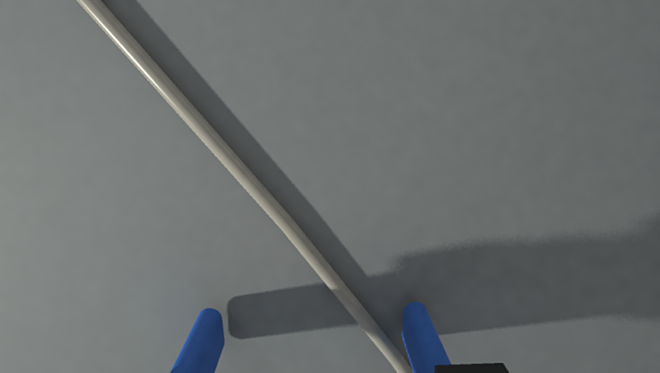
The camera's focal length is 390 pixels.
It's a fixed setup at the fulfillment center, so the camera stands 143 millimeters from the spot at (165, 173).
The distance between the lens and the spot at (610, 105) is 138 millimeters.
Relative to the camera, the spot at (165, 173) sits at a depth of 143 millimeters.
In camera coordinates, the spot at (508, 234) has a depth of 151 millimeters.
